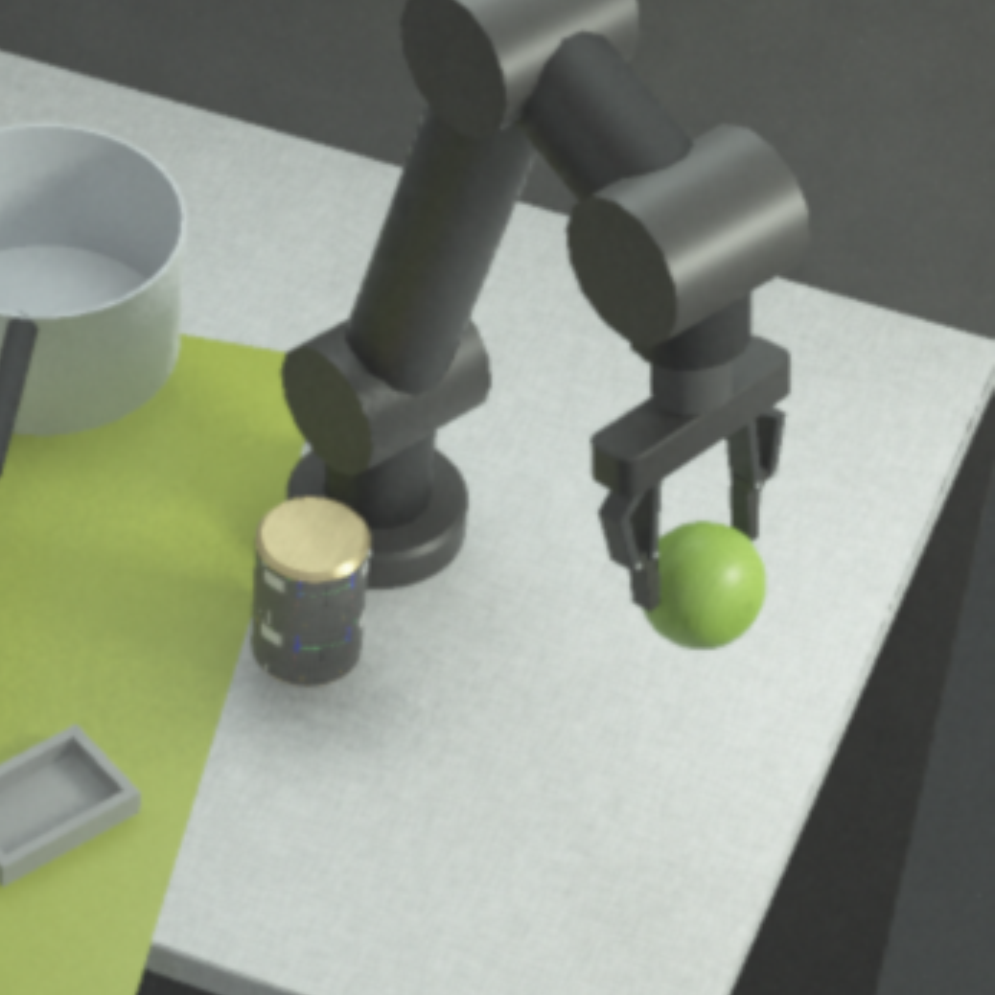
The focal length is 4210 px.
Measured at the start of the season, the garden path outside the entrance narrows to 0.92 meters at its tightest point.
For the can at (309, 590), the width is 0.07 meters.
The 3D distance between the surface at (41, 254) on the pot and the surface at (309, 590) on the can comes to 0.46 meters.
